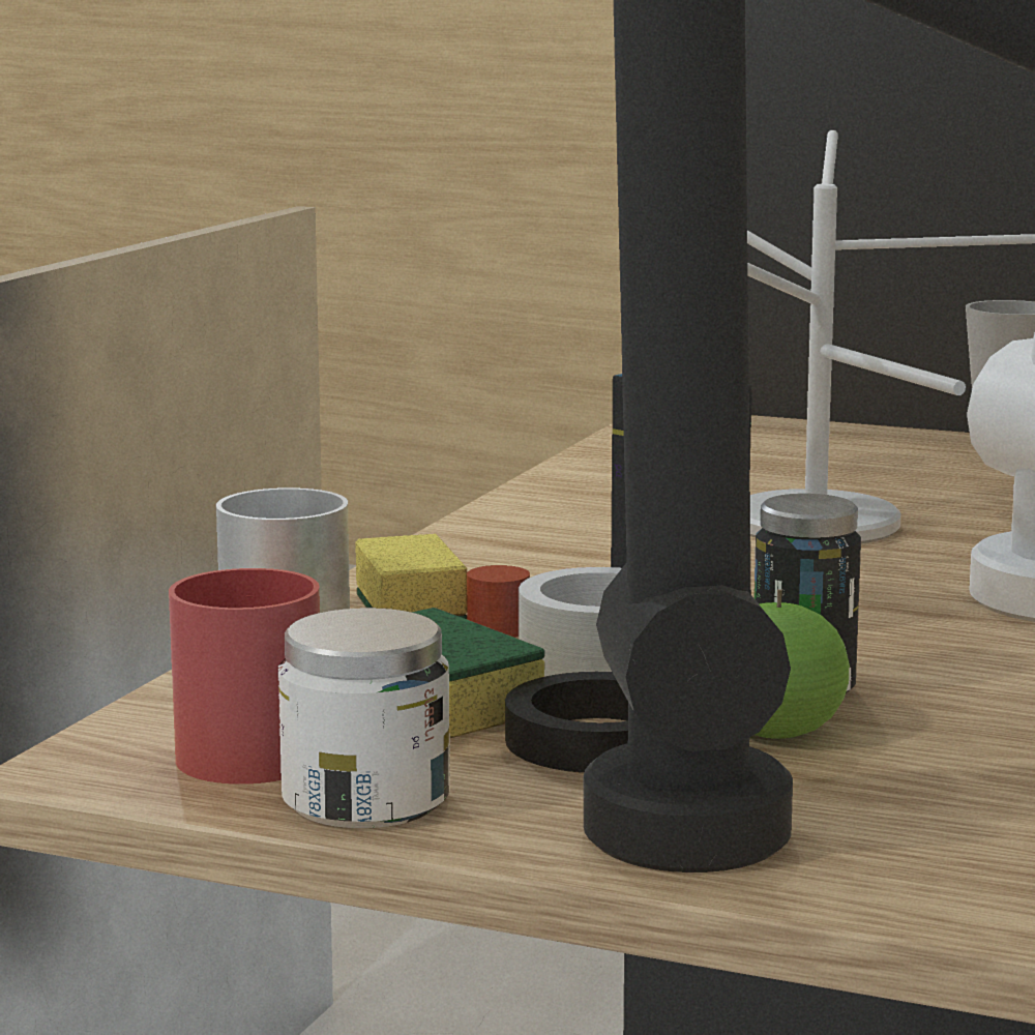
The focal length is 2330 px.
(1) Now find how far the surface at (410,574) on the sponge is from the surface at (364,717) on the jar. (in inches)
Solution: Just about 14 inches.
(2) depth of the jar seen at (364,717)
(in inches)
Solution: About 46.2 inches from the camera.
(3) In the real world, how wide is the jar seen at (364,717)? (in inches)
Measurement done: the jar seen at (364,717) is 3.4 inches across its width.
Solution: It's 3.4 inches.
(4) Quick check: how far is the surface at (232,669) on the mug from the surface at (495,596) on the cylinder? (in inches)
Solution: It comes to 11.7 inches.
